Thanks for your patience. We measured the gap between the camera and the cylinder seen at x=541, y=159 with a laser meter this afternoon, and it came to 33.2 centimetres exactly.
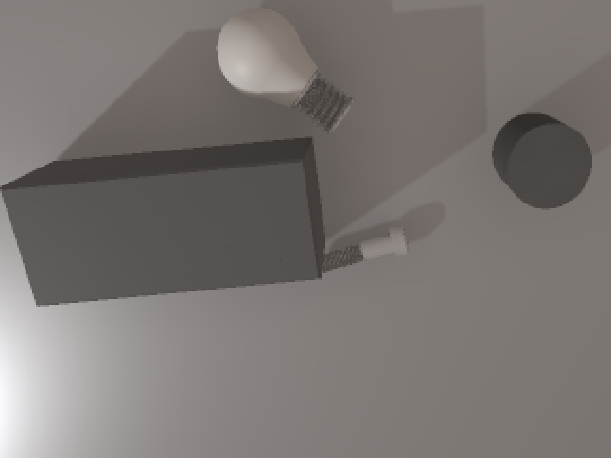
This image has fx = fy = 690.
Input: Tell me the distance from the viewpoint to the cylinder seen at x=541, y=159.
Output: The camera is 33.2 centimetres from the cylinder seen at x=541, y=159.
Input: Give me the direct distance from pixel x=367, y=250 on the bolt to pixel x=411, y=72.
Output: 9.6 centimetres
